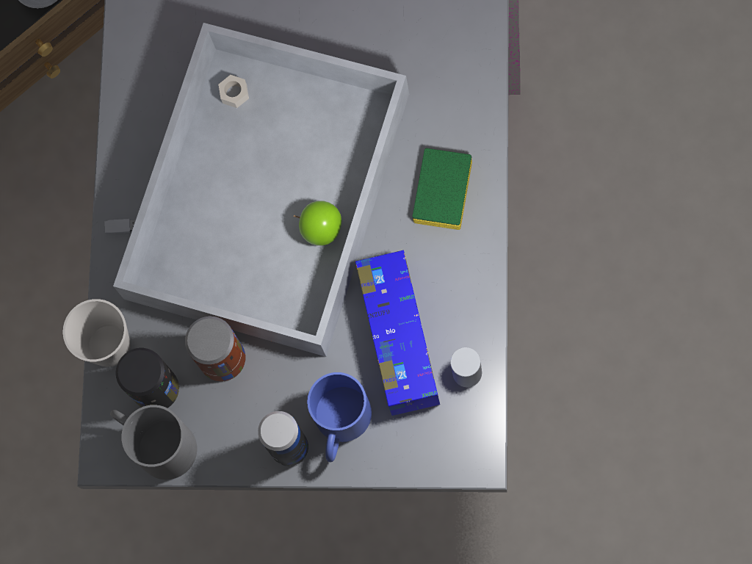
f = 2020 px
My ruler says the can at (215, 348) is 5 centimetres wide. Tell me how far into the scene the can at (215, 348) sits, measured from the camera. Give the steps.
Actual size = 5.0 cm (your figure)
Edges: (195, 362), (235, 335)
Size in pixels = √((235 − 195)² + (362 − 335)²) = 48 px
Depth = focal length × actual size ÷ size in pixels = 2020 × 5.0 ÷ 48 = 210.4 cm
